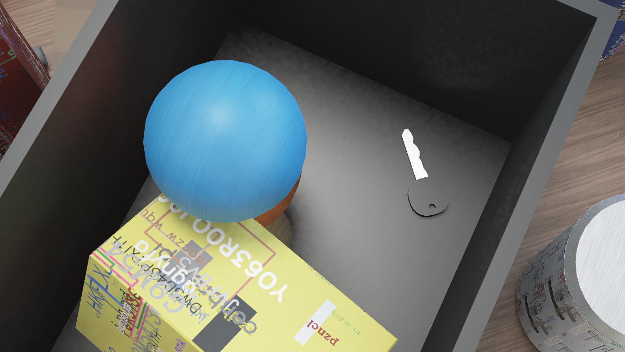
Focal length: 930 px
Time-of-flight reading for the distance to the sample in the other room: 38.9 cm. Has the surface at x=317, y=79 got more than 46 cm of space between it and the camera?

Yes

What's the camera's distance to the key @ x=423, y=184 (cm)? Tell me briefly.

In camera coordinates, the key @ x=423, y=184 has a depth of 53.9 cm.

